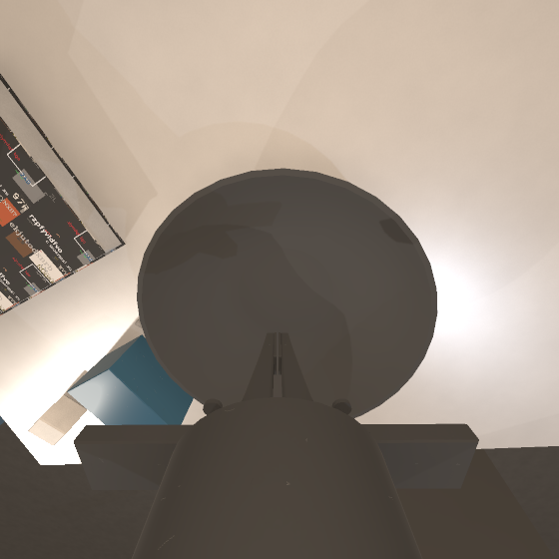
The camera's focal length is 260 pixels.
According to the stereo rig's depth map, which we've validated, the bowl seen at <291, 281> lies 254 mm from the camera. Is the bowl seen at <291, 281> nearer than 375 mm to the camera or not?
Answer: Yes.
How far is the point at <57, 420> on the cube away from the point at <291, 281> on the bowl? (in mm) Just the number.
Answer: 353
